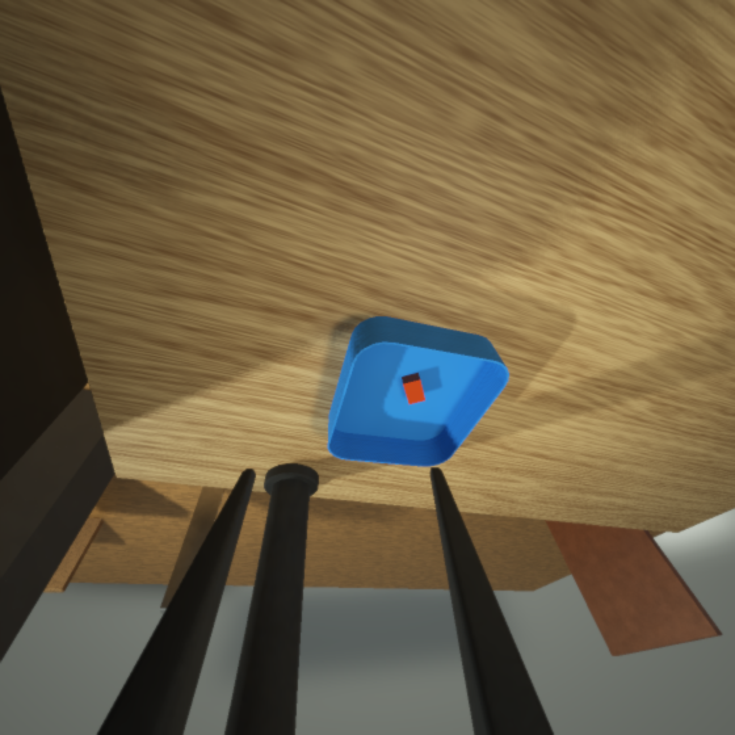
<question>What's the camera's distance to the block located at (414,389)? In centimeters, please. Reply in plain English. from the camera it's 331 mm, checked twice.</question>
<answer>33.1 centimeters.</answer>
